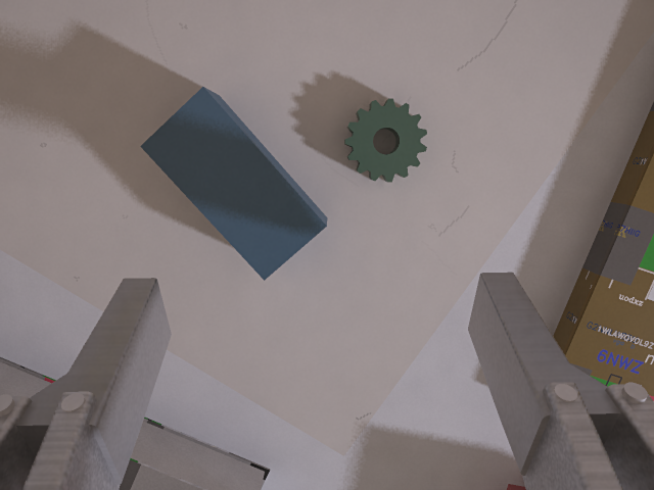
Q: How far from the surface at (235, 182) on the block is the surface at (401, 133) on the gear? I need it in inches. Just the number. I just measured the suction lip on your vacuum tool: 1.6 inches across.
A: 2.6
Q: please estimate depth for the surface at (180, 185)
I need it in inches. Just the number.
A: 6.9
